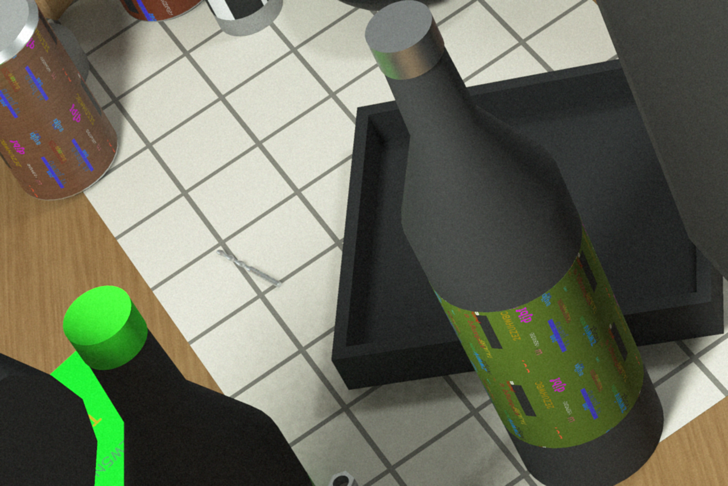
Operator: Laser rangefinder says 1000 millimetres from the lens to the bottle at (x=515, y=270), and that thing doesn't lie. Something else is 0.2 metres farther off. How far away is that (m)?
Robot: 1.2
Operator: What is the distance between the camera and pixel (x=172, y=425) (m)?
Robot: 0.932
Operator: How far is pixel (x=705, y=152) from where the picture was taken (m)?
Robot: 0.941
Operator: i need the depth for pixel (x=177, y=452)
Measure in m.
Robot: 0.936
